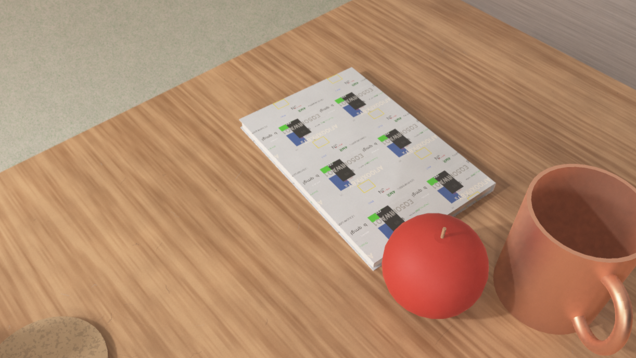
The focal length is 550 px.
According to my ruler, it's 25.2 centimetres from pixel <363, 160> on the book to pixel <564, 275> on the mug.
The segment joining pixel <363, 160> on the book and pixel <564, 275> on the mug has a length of 25.2 centimetres.
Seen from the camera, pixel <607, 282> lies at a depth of 40.6 centimetres.
